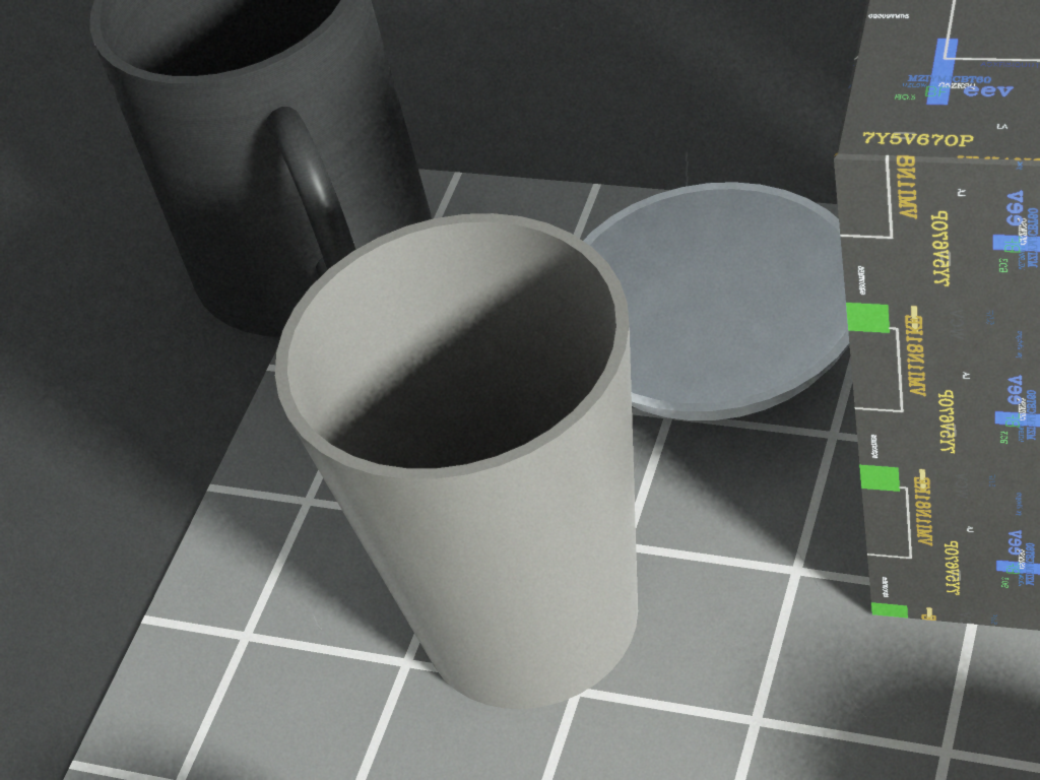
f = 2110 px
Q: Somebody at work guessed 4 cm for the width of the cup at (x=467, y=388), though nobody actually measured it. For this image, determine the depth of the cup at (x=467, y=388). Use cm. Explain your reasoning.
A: Actual span ≈ 7.8 cm
Endpoints: (317, 466), (632, 457)
Span in the image = √((632 − 317)² + (466 − 457)²) = 315 px
Depth = focal length × actual span ÷ span in the image = 2110 × 7.8 ÷ 315 = 52.2 cm
